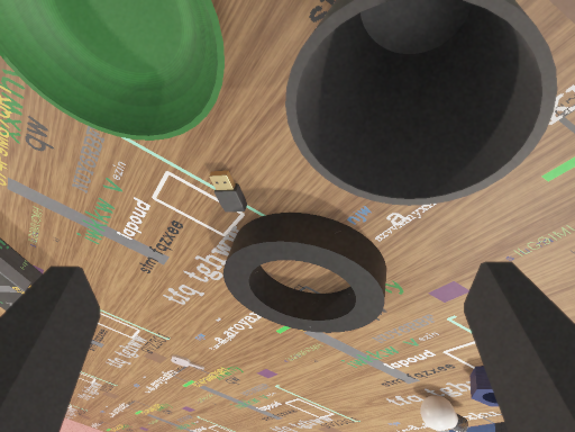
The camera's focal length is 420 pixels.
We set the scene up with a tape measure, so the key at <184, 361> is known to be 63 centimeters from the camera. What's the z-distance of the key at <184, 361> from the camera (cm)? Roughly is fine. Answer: 63 centimeters
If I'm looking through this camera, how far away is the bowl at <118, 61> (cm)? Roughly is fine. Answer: 26 centimeters
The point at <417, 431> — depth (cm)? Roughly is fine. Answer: 65 centimeters
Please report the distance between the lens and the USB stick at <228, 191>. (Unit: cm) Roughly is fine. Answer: 32 centimeters
